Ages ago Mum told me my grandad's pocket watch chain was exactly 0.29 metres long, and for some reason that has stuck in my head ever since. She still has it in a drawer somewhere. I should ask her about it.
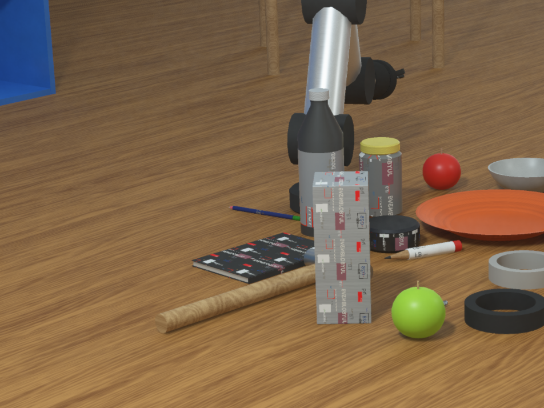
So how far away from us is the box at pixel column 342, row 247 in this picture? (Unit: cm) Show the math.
True size ≈ 6.8 cm
Endpoints: (314, 248), (369, 247)
Apparent size = √((369 − 314)² + (248 − 247)²) = 55 px
Focal length ≈ 1560 px
Distance from the camera = focal length × true size ÷ apparent size = 1560 × 6.8 ÷ 55 = 192.9 cm
